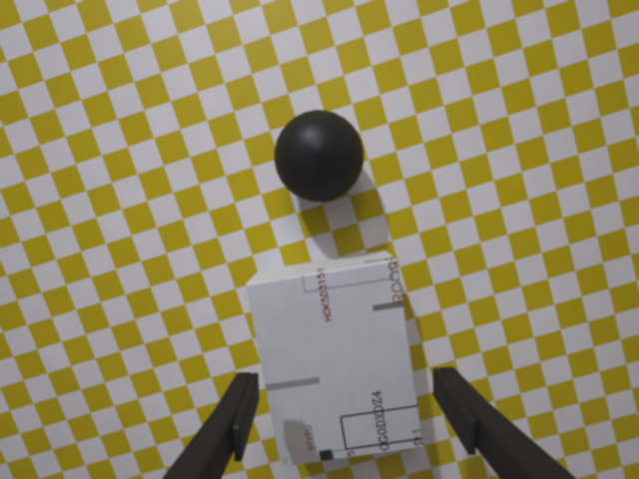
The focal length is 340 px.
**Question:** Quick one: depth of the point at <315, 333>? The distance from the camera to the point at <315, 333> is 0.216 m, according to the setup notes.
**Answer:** 0.216 m

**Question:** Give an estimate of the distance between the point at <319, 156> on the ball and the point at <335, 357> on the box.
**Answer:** 0.126 m

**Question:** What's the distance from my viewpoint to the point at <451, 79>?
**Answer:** 0.24 m

